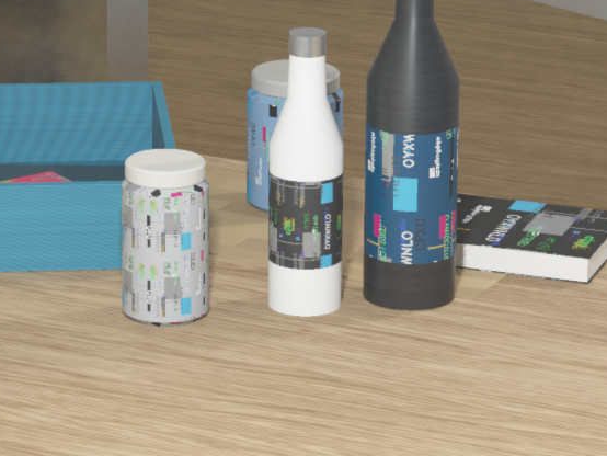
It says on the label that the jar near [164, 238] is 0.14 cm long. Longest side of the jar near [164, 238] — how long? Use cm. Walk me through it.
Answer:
0.14 cm can't be right, so I'll go by the picture.
Depth: about 304.2 cm
Opposite edges: (165, 149), (165, 326)
Size in pixels = 326 - 149 = 177 px
Focal length: about 3780 px
Physical size = depth * size in pixels / focal length = 304.2 * 177 / 3780 = 14.2 cm
